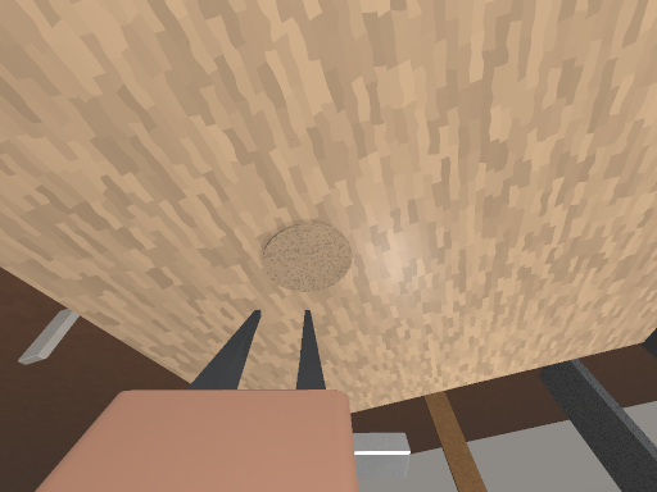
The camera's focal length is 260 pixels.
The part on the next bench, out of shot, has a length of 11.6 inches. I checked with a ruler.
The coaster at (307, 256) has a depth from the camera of 10.7 inches.
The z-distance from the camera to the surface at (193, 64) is 6.6 inches.
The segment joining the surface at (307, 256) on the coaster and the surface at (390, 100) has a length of 6.3 inches.
